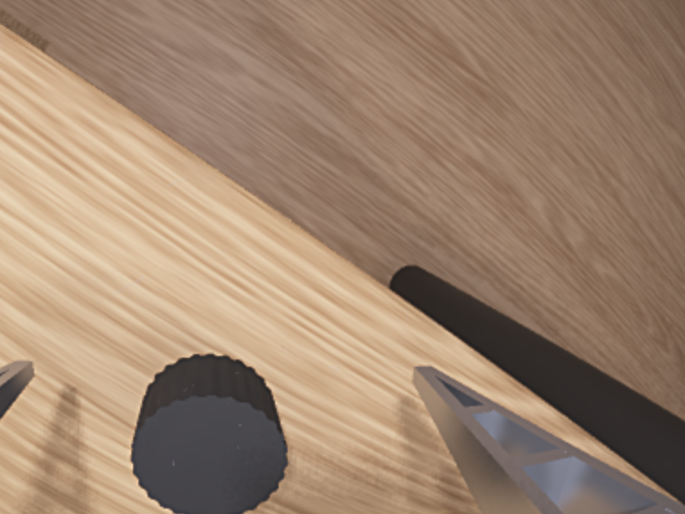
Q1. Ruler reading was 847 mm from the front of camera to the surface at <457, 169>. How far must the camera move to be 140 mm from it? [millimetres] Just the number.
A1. 707

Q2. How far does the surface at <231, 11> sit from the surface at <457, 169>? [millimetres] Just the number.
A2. 459

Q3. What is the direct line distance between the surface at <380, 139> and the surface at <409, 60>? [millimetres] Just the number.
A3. 145

